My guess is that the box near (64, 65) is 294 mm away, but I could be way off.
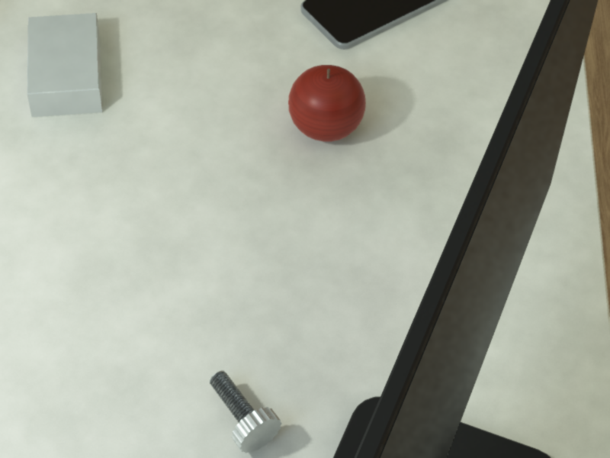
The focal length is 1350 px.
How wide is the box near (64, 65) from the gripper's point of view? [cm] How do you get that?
Depth ~ 126.5 cm
Edges: (27, 66), (100, 63)
Span in the image = sqrt((100 - 27)**2 + (66 - 63)**2) = 73 px
Physical span = depth * span in the image / focal length = 126.5 * 73 / 1350 = 6.8 cm
